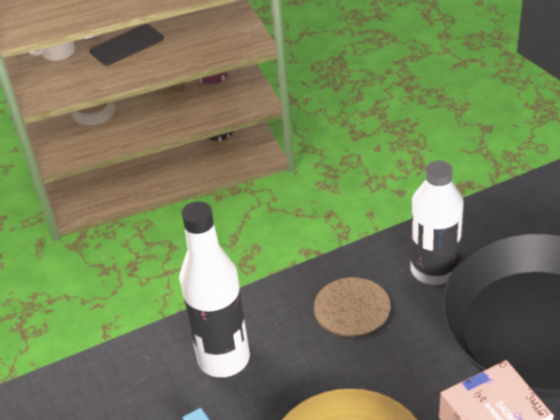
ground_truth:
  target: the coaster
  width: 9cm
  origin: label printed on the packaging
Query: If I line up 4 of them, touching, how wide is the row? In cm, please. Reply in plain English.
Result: That comes to 36 cm.
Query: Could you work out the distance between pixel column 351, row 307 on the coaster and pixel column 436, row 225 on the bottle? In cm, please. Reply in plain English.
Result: The Euclidean distance from pixel column 351, row 307 on the coaster to pixel column 436, row 225 on the bottle measures 14 cm.
